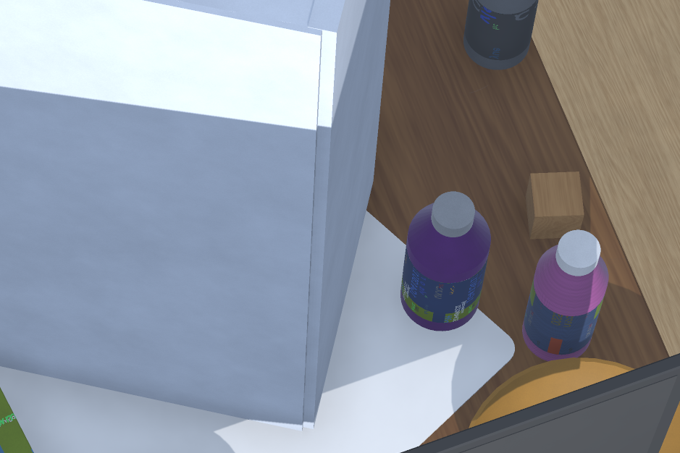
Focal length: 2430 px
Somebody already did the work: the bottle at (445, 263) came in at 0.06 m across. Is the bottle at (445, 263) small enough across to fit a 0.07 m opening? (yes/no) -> yes
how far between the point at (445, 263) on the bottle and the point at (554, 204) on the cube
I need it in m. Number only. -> 0.15
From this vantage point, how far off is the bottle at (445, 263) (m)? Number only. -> 1.79
